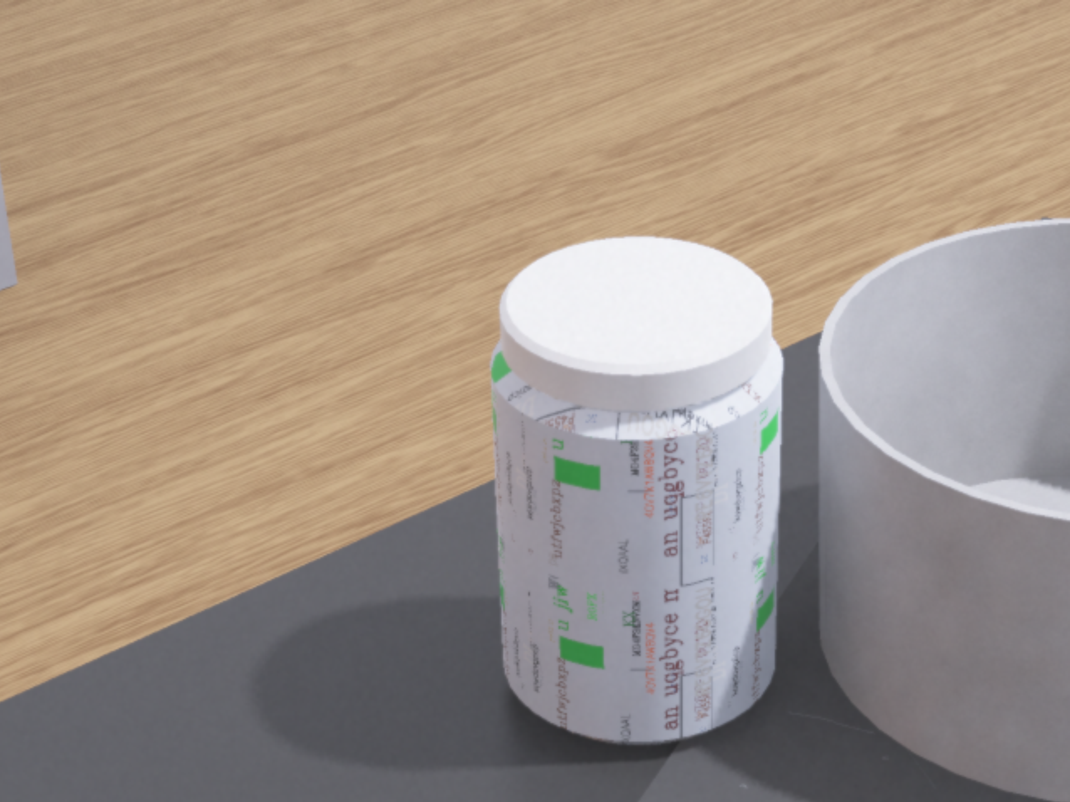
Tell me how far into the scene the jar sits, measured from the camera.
714 mm.
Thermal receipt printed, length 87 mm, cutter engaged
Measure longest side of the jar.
143 mm.
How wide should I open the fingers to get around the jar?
78 mm.
